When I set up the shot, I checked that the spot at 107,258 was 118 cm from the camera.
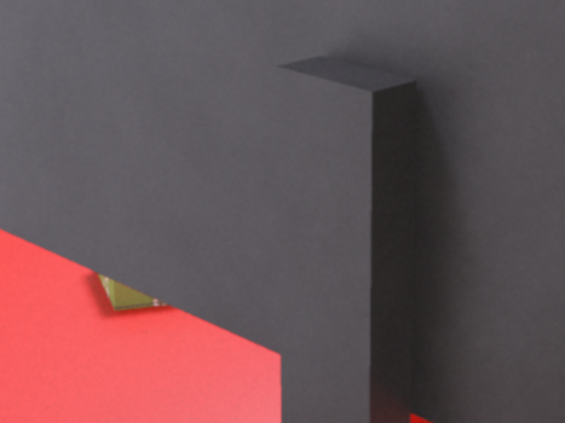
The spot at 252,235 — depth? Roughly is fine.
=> 105 cm
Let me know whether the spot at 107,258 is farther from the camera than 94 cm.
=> yes
